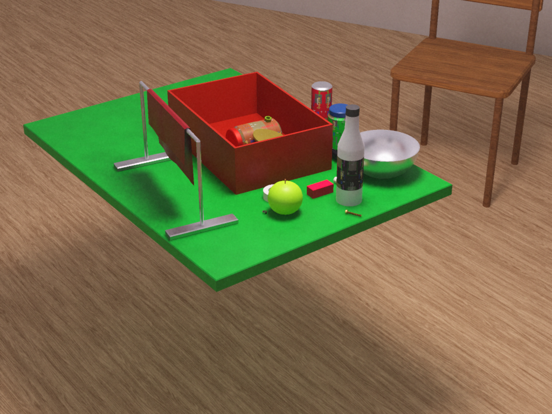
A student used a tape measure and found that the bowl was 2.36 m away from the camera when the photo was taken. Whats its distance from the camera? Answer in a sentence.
I'll go with the given 2.36 m.
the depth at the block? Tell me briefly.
Depth: 2.2 m.
